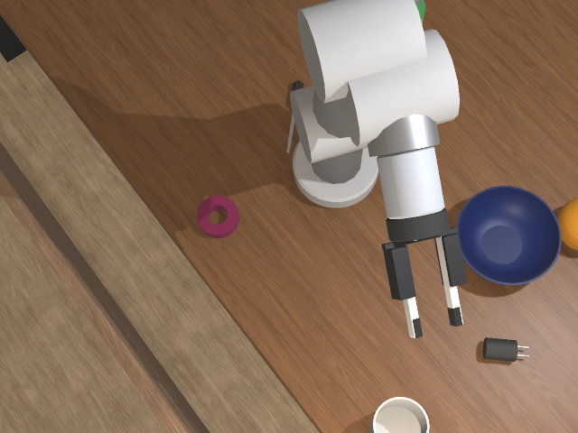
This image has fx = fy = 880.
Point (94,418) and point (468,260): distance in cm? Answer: 109.8 cm.
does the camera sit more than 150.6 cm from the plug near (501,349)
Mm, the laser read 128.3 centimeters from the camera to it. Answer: No.
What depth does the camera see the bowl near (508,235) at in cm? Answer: 136.6 cm.
